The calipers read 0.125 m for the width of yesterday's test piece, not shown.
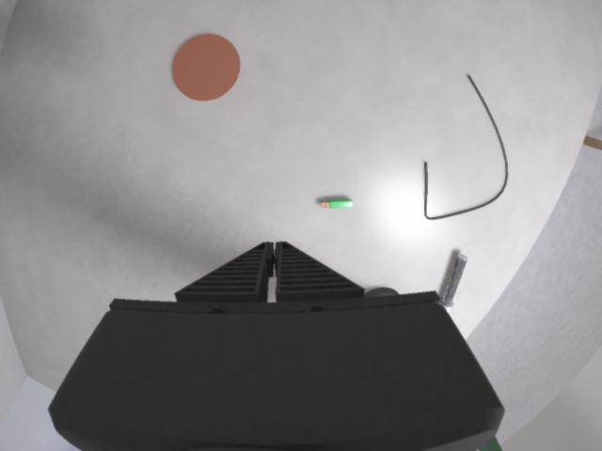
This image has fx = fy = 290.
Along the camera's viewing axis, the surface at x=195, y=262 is 0.429 m out.
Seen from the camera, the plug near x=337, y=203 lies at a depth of 0.395 m.
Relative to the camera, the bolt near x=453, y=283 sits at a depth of 0.459 m.
